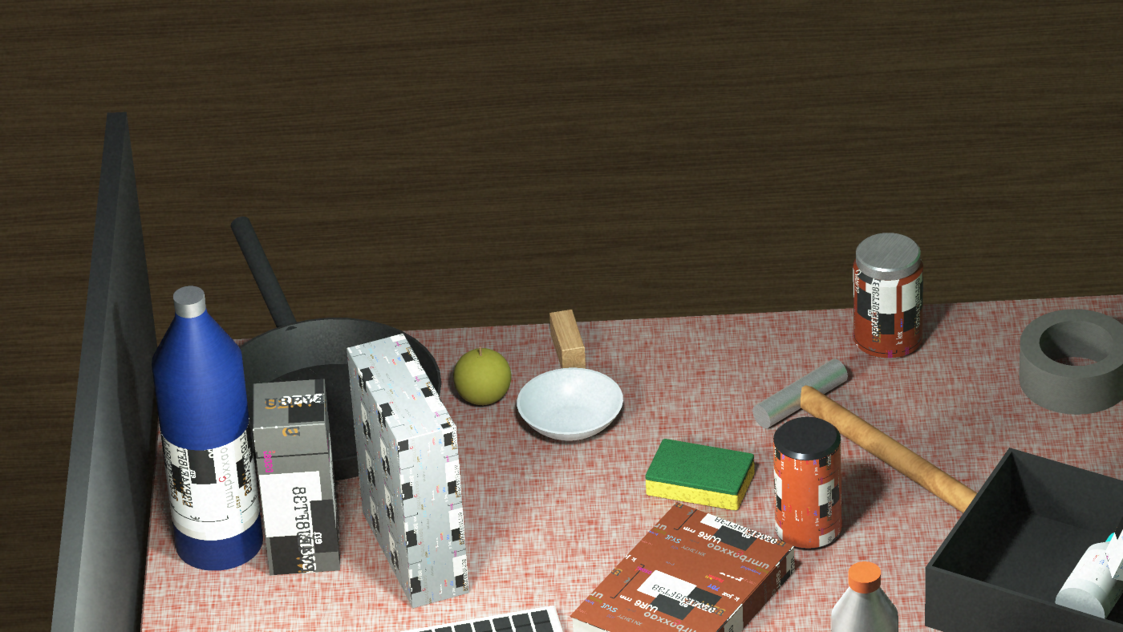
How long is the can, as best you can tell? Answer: I'd say 0.13 m.
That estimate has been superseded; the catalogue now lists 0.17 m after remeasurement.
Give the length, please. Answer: 0.17 m end to end.
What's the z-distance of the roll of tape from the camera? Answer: It's 5.58 m away.
